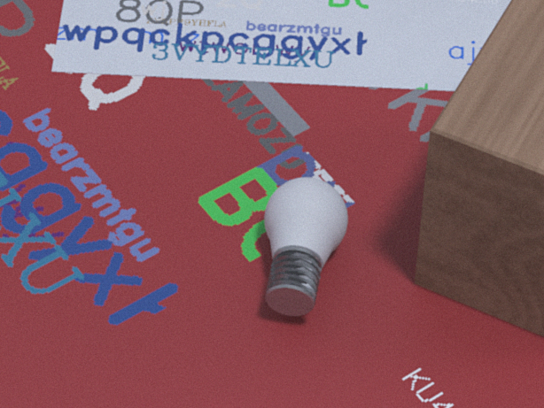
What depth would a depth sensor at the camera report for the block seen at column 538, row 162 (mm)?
Around 517 mm.
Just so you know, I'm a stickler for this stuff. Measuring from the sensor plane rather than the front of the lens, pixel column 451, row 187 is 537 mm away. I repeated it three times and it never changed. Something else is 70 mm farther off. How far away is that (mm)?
607 mm.
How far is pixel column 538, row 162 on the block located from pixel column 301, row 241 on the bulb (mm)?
Around 76 mm.
